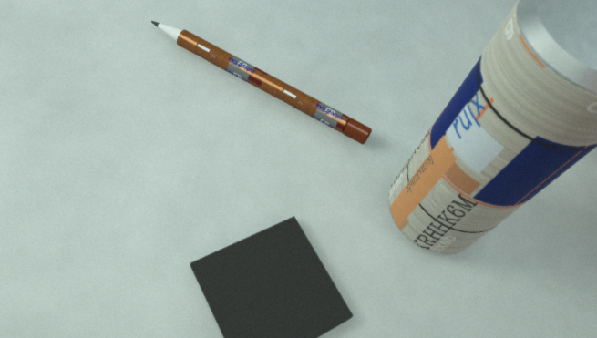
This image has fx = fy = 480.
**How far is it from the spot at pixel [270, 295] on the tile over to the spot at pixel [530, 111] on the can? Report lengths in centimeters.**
13.3

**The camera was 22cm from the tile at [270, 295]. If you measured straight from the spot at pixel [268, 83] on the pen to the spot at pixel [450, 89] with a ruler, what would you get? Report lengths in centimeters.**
12.3

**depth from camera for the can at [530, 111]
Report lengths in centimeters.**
15.7

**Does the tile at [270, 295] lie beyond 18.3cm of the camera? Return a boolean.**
true

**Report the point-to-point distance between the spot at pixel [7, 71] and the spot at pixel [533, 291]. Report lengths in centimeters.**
30.4

